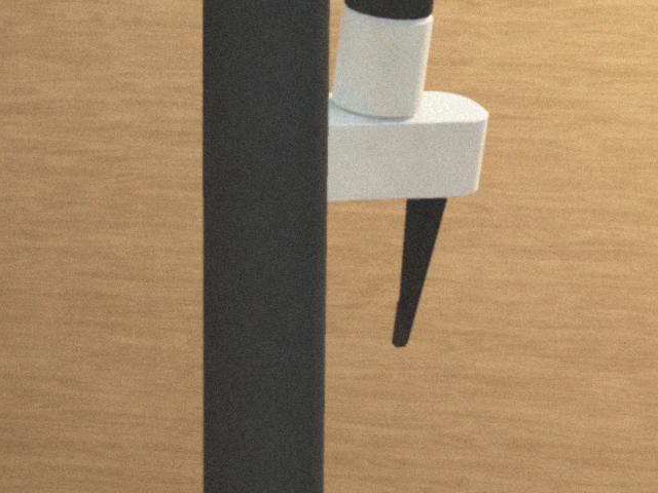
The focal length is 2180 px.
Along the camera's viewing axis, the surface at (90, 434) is 4.43m out.
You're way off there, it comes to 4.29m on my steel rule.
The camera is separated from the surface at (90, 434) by 4.29m.
